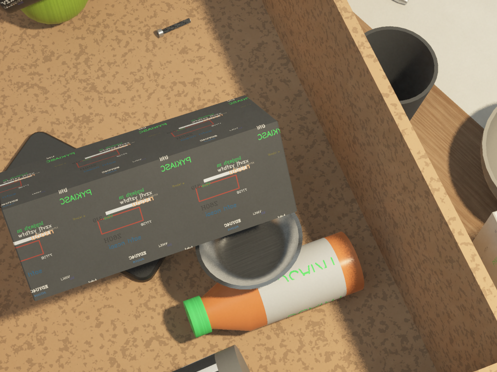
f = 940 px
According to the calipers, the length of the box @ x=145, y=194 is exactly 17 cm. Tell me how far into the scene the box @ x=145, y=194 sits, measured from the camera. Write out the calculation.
Actual size ≈ 17.0 cm (your figure)
Endpoints: (12, 238), (283, 148)
Size in the image = √((283 − 12)² + (238 − 148)²) = 286 px
Depth = focal length × actual size / size in the image = 940 × 17.0 / 286 = 55.9 cm
